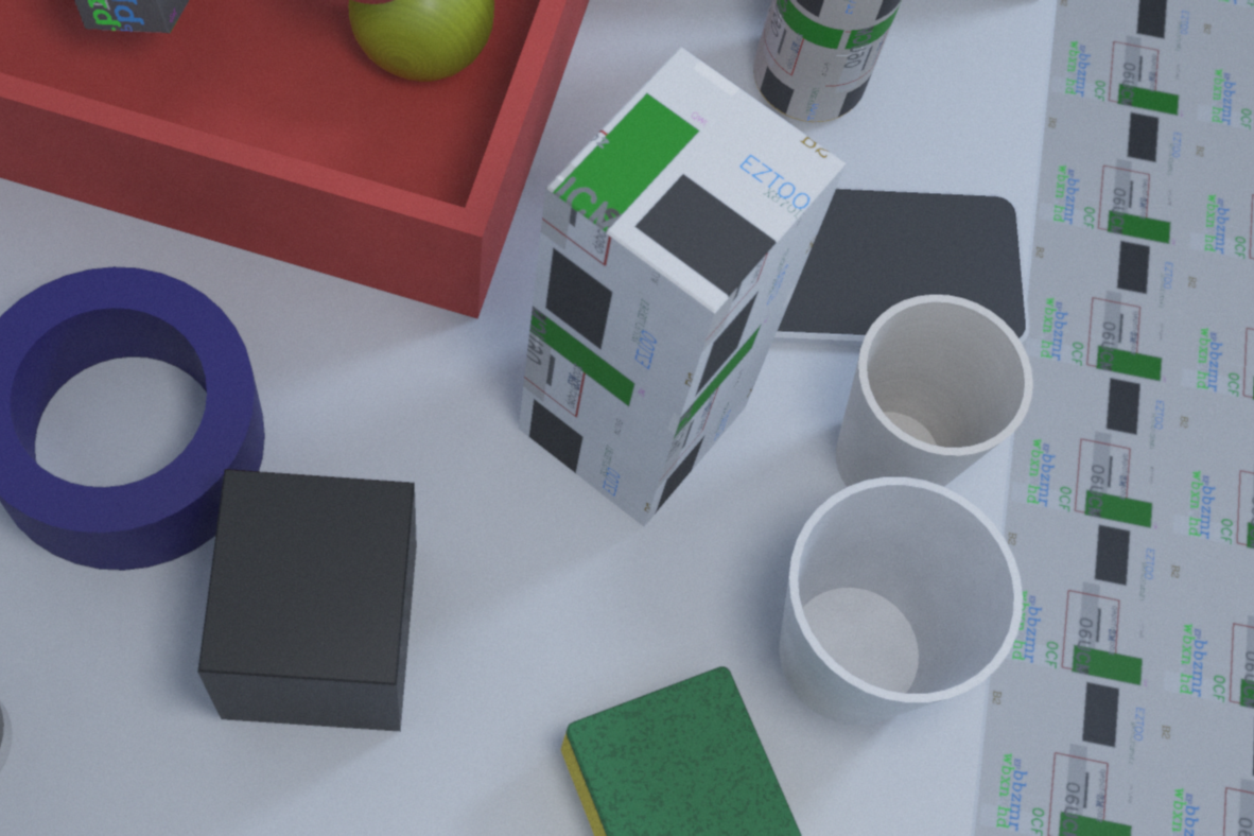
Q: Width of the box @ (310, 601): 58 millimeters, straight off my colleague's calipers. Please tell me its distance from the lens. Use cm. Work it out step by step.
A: Real size: about 5.8 cm (your figure)
Opposite edges: (208, 593), (410, 607)
Size in pixels = sqrt((410 - 208)^2 + (607 - 593)^2) = 202 px
Focal length: about 1790 px
Distance from the camera = focal length * real size / size in pixels = 1790 * 5.8 / 202 = 51.4 cm
